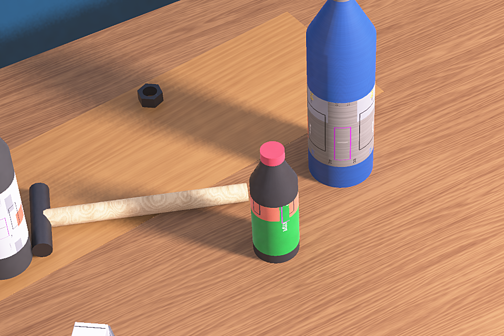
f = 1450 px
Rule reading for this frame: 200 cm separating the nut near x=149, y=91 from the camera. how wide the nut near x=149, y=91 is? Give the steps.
Distance ≈ 200.0 cm, as given
Edges: (138, 95), (162, 95)
Apparent span = 162 - 138 = 24 px
Actual span = distance × apparent span / focal length = 200.0 × 24 / 1450 = 3.3 cm
